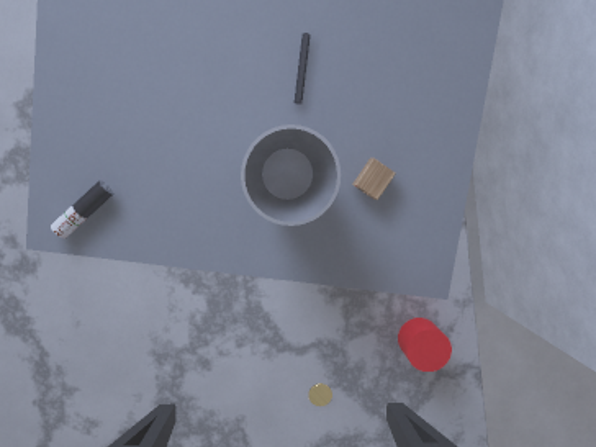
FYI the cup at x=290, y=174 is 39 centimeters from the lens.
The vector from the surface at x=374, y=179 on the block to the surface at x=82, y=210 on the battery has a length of 23.7 centimeters.
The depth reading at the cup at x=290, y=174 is 39 centimeters.
